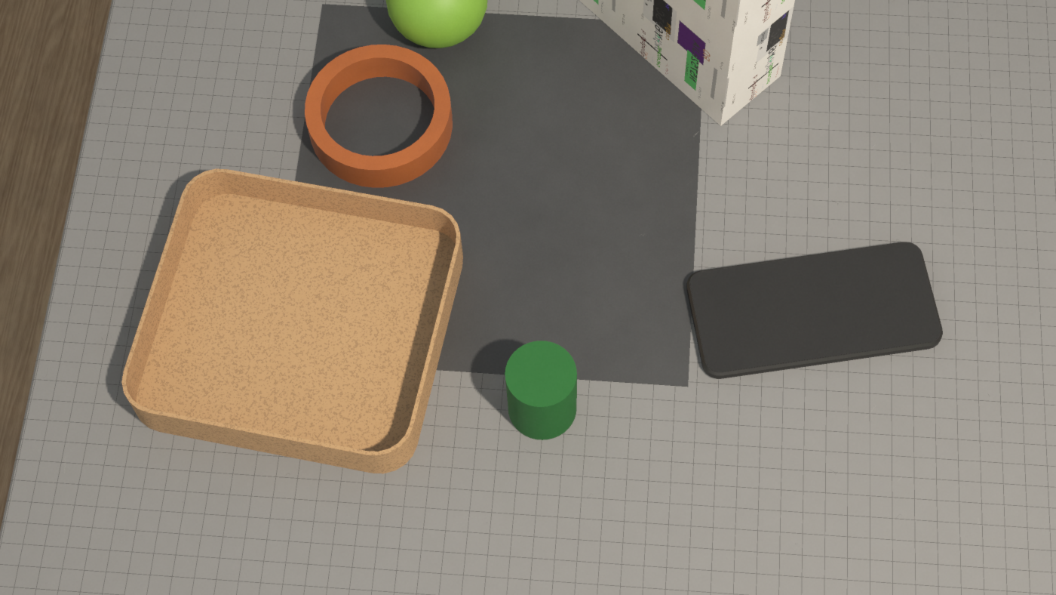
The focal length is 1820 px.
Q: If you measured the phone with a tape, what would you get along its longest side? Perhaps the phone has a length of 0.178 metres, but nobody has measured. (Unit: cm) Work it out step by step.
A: Distance from the camera ≈ 115.5 cm
Edge pixels: (694, 326), (932, 292)
Apparent size = √((932 - 694)² + (326 - 292)²) = 240 px
True size = distance from the camera · apparent size / focal length = 115.5 · 240 / 1820 = 15.2 cm
